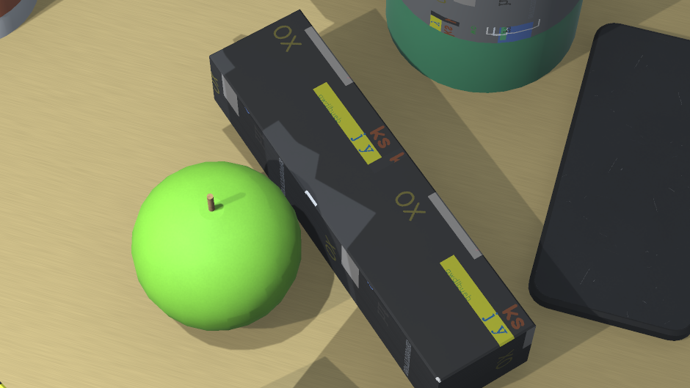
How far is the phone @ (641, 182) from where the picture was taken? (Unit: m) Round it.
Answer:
0.72 m
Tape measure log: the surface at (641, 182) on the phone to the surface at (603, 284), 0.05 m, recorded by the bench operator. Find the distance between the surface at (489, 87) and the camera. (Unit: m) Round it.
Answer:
0.71 m
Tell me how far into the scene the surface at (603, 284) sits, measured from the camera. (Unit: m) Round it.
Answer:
0.66 m
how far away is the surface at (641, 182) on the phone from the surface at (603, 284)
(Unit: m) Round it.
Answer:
0.05 m
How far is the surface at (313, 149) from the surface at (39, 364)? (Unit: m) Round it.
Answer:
0.14 m
